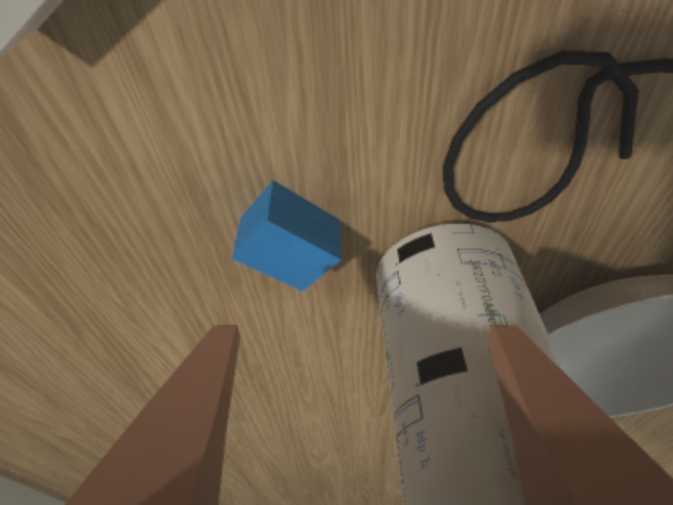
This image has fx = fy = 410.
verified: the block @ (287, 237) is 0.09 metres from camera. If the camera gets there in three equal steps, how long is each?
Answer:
That would be 0.03 metres.
